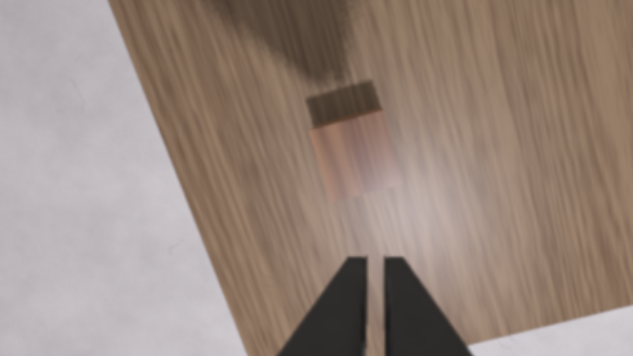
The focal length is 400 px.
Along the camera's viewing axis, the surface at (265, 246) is 25.7 centimeters out.
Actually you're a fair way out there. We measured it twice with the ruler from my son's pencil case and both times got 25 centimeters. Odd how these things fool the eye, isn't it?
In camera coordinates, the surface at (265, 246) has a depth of 25 centimeters.
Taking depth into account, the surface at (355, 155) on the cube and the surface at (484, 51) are 9.4 centimeters apart.
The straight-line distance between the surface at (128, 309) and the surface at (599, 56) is 31.8 centimeters.
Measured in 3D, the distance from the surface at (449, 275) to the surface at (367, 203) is 6.8 centimeters.
